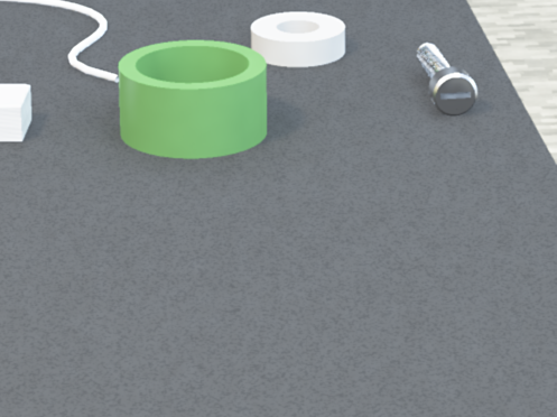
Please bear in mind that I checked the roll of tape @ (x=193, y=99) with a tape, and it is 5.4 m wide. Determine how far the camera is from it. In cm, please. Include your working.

5.4 m can't be right, so I'll go by the picture.
Actual size ≈ 9.6 cm
Edge pixels: (120, 99), (266, 99)
Size in pixels = 266 - 120 = 146 px
Focal length ≈ 2560 px
Depth = focal length * actual size / size in pixels = 2560 * 9.6 / 146 = 168.3 cm
